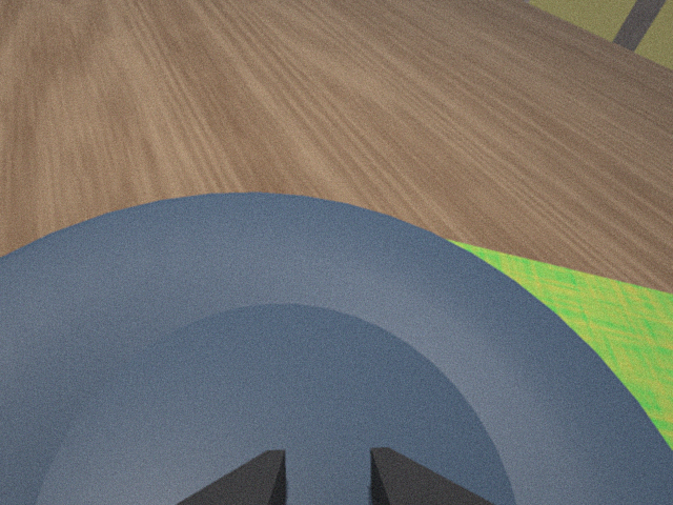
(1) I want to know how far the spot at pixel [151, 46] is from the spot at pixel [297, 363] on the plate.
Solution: Estimated: 0.309 m.
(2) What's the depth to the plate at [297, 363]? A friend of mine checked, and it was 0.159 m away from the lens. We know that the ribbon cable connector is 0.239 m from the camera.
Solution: 0.159 m from the camera.
